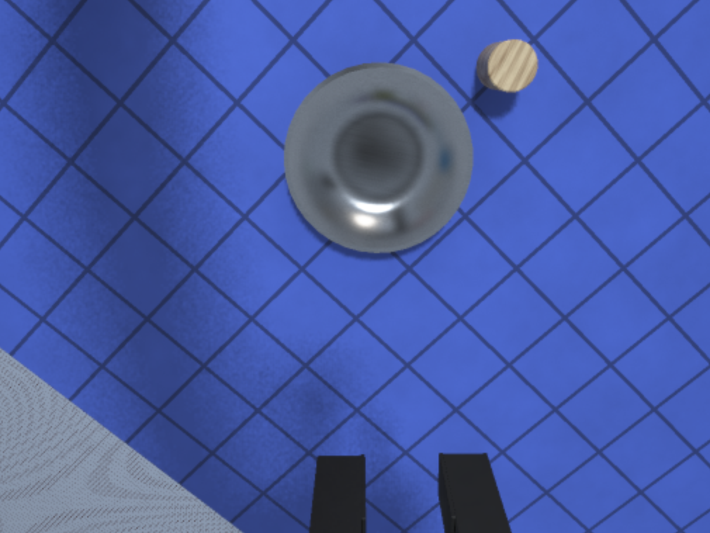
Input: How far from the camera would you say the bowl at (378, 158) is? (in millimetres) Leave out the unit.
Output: 405
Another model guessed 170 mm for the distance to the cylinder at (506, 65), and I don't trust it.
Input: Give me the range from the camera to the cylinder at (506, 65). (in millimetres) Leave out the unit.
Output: 350
